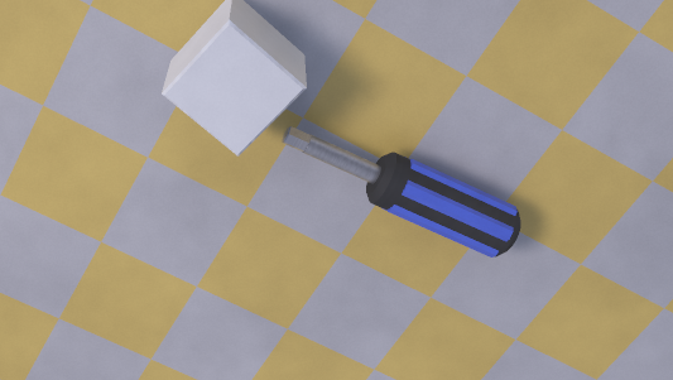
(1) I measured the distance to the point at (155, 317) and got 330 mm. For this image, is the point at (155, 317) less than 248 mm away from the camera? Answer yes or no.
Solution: No.
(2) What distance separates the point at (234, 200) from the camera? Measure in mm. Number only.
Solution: 310
